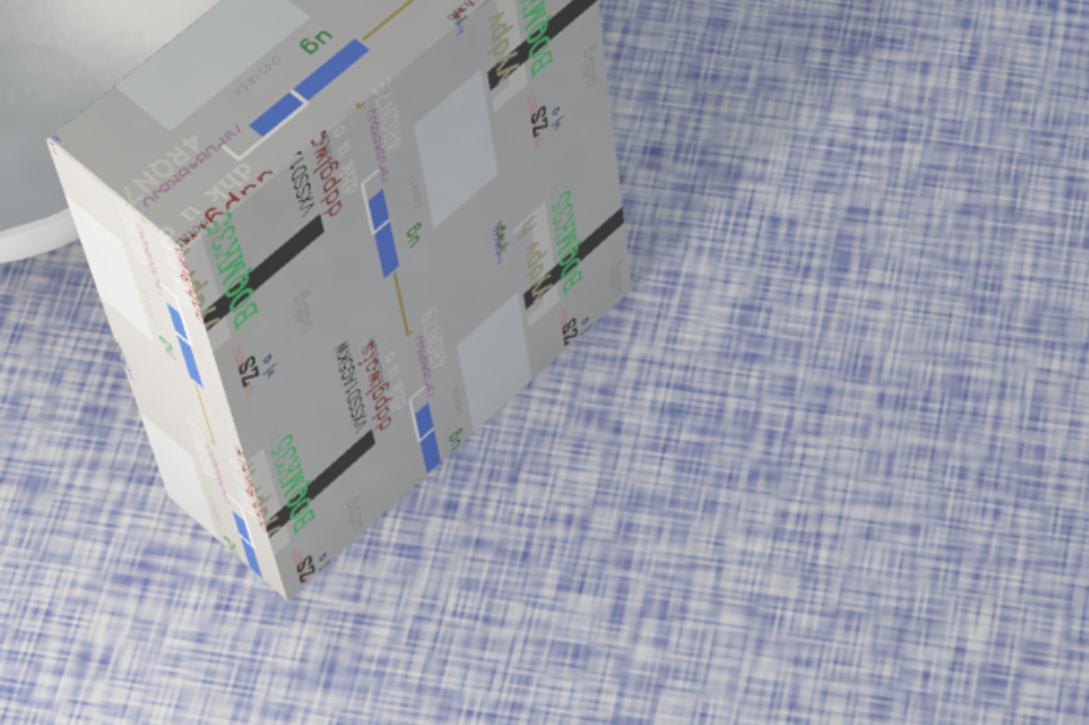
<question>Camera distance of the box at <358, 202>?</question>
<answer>1065 millimetres.</answer>
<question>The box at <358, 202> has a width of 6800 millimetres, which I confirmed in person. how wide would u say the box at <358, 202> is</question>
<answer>It looks closer to 194 millimetres, so I'd double-check that 6800 millimetres.</answer>
